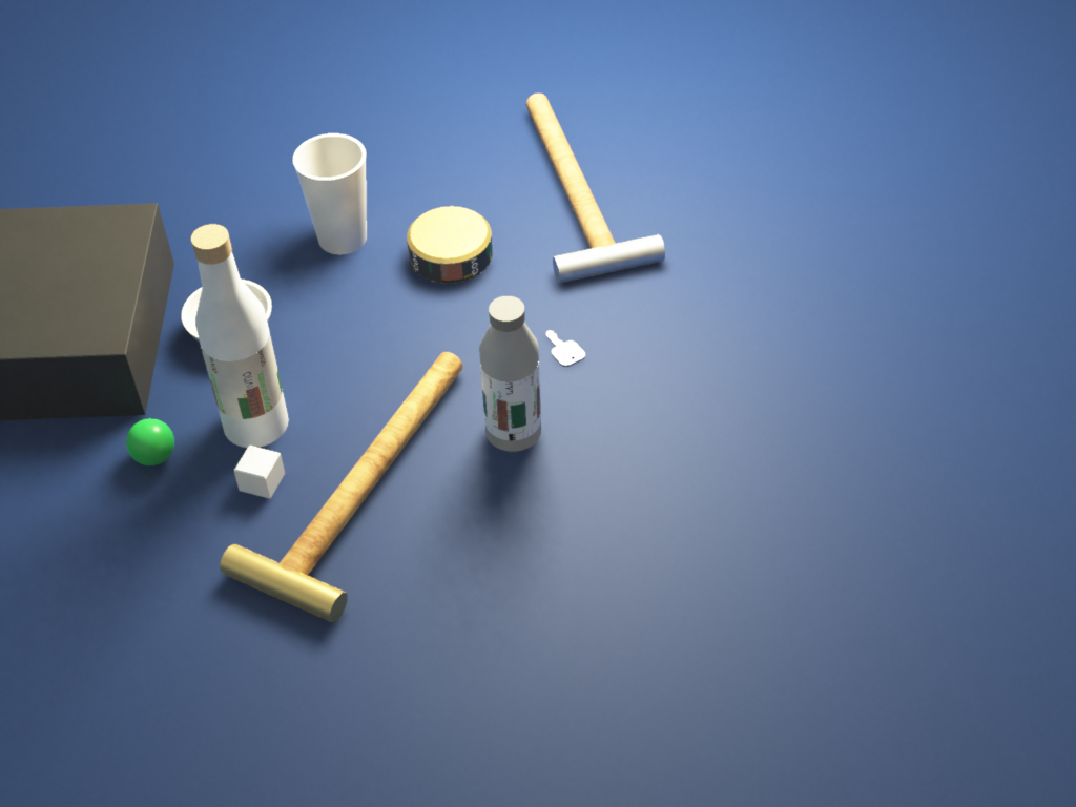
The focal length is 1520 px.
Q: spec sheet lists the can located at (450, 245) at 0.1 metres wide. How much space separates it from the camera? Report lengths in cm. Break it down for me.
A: Actual size ≈ 10.0 cm (your figure)
Endpoints: (408, 245), (491, 245)
Apparent size = 491 − 408 = 83 px
Depth = focal length × actual size ÷ apparent size = 1520 × 10.0 ÷ 83 = 183.1 cm
